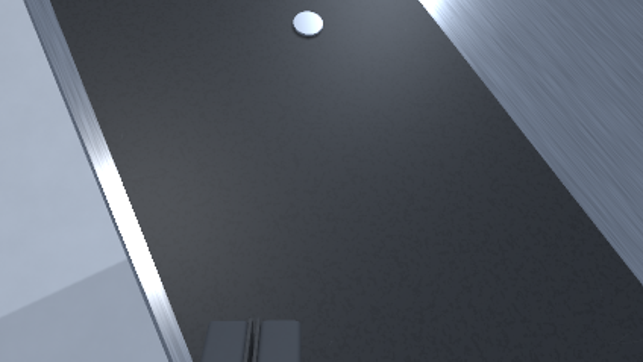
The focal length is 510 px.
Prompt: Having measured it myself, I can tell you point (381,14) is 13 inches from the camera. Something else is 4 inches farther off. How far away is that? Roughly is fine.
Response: 17 inches

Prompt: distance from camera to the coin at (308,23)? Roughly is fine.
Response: 13 inches

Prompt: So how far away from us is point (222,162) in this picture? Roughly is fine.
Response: 11 inches

